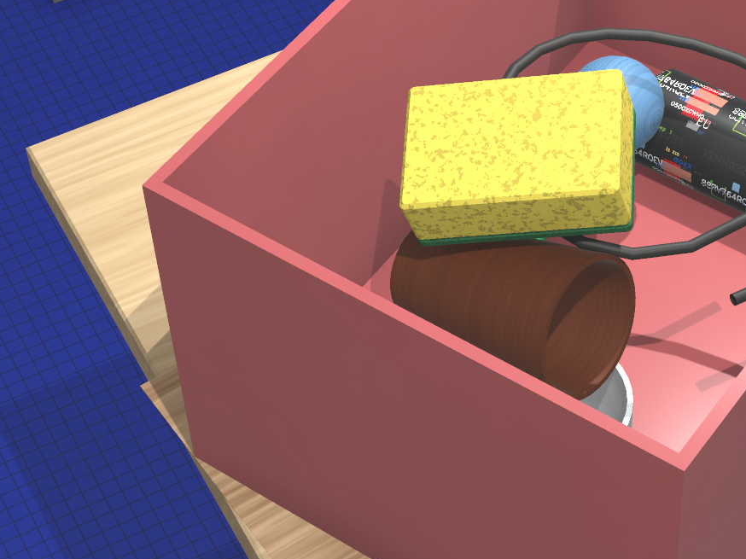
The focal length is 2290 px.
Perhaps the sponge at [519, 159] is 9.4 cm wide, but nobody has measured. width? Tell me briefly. In reality, the sponge at [519, 159] is 7.9 cm wide.
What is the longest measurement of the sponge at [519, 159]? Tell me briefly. Along its longest axis, the sponge at [519, 159] measures 11.5 cm.
